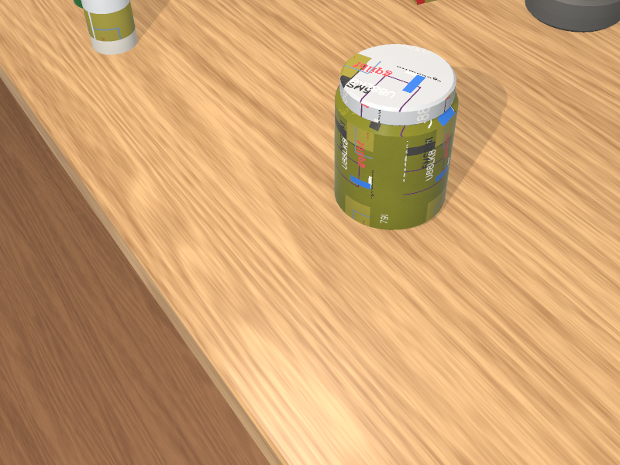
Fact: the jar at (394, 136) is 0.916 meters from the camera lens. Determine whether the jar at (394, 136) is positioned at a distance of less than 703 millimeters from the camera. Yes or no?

No.

